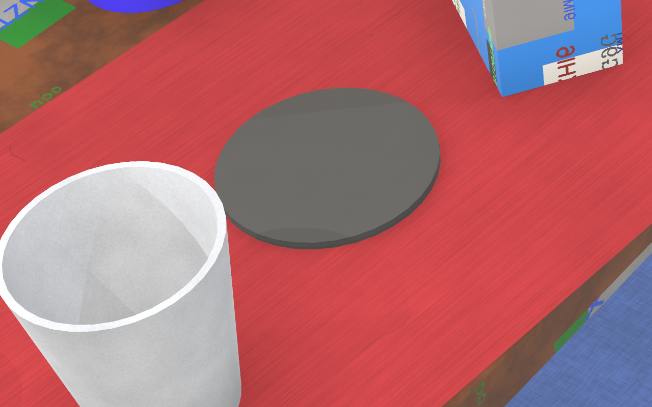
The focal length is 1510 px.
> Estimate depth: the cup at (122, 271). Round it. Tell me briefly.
23in.
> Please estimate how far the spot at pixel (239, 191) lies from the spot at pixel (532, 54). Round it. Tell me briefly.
About 6in, straight-line.
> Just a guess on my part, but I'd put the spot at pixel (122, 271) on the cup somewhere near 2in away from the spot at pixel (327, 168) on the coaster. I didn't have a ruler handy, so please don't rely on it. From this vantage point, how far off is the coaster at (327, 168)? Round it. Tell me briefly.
It's about 26in away.
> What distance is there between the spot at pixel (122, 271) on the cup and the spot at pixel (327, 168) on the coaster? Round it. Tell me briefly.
About 5in, straight-line.
